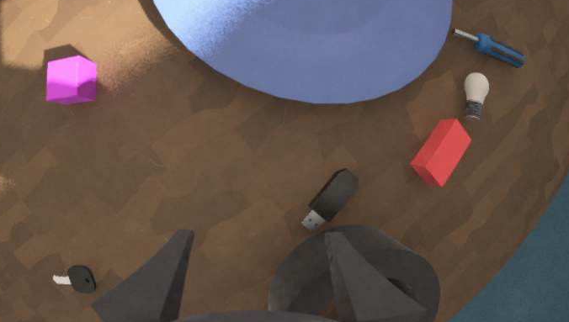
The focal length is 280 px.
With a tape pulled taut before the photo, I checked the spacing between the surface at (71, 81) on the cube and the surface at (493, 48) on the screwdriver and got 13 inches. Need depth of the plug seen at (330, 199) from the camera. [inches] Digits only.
7.4
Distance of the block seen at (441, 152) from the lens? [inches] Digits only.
7.3
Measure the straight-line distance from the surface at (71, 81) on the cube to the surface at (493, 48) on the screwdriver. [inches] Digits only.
13
